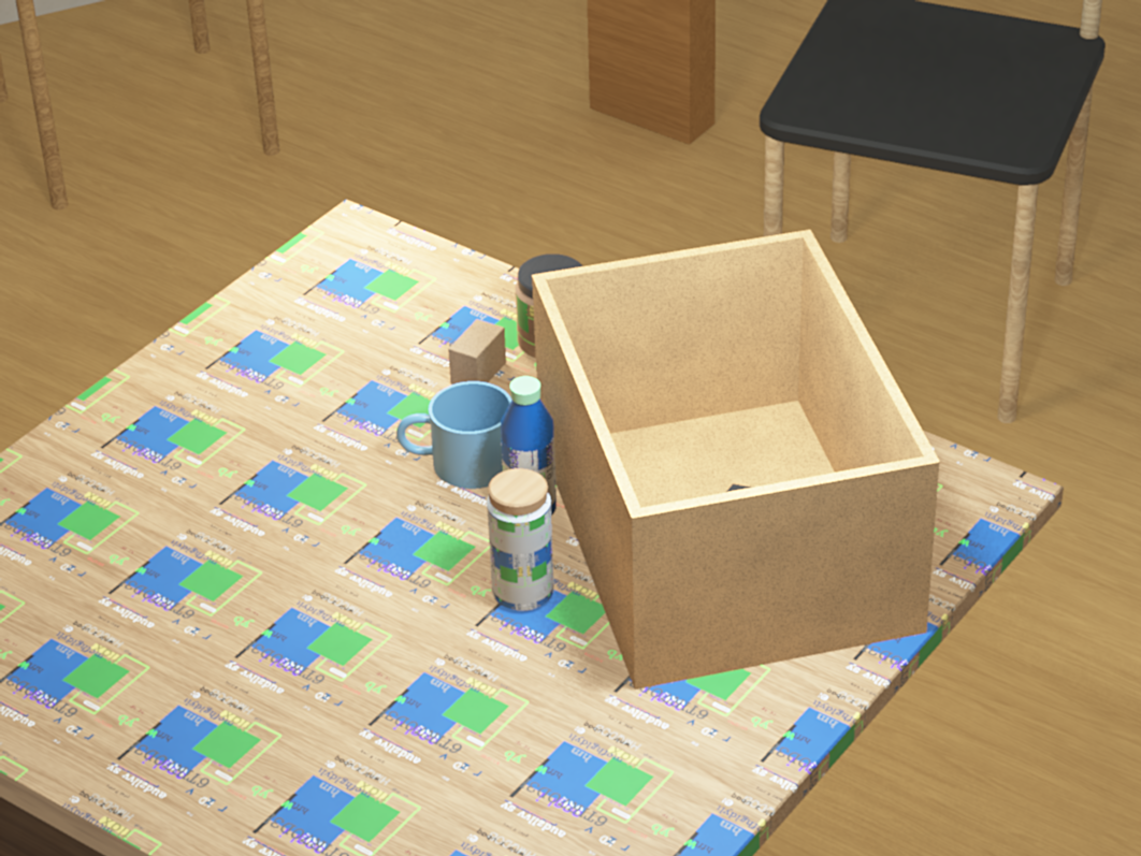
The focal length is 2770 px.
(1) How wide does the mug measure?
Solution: 0.11 metres
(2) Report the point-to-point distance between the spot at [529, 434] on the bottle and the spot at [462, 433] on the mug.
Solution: 0.1 metres
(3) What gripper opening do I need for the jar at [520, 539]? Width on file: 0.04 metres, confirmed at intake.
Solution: 0.04 metres
